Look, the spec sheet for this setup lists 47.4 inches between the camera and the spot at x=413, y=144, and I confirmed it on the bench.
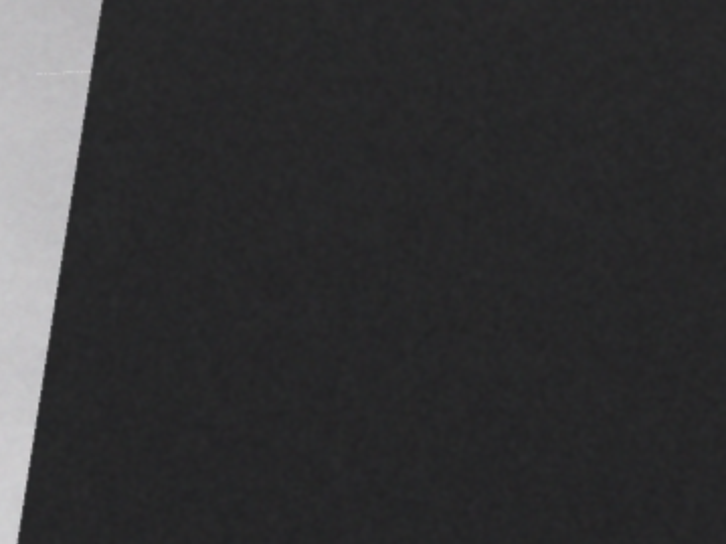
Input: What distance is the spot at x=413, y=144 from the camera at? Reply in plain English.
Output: The camera depth at the spot at x=413, y=144 is 47.4 inches.
